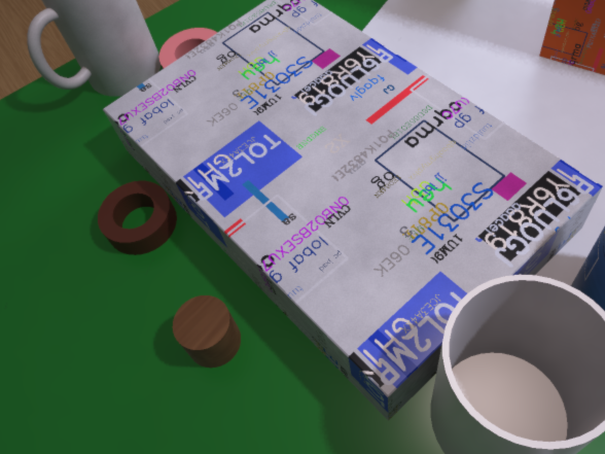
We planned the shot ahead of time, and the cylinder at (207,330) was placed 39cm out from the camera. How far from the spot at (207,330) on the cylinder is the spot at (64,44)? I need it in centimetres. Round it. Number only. 186
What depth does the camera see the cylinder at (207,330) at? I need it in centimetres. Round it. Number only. 39
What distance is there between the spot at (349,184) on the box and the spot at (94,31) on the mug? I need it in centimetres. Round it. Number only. 26
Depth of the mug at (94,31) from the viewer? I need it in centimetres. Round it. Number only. 50
